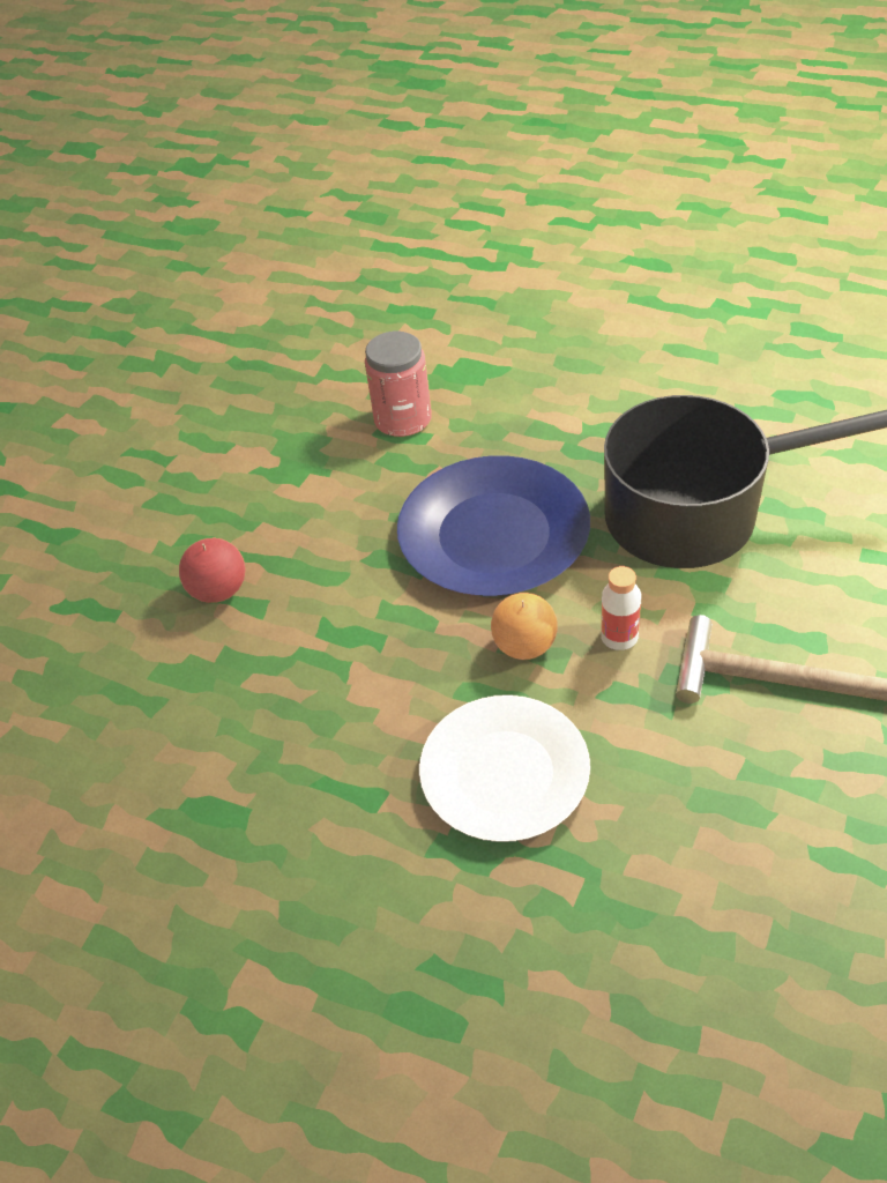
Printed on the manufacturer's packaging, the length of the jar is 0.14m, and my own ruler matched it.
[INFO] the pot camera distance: 1.56m
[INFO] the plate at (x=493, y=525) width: 0.24m
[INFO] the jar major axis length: 0.14m
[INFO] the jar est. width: 0.08m
